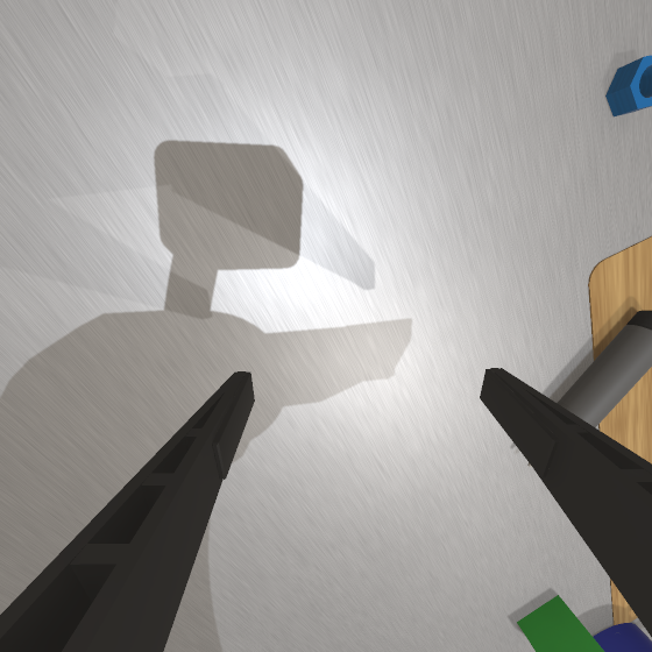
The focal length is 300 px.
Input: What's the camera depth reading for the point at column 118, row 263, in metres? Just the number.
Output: 0.099
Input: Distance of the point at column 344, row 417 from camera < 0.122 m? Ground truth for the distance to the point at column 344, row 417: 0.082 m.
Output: yes
